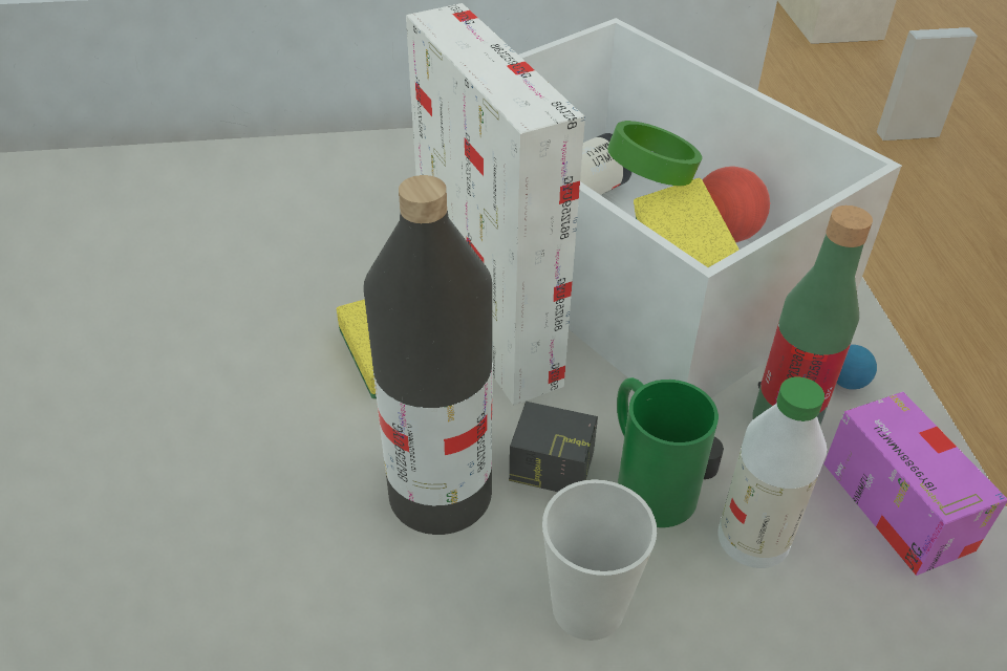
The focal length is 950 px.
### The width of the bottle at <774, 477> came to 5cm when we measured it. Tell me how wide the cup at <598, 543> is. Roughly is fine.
7cm wide.

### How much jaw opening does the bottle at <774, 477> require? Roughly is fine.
According to the information above, 5cm.

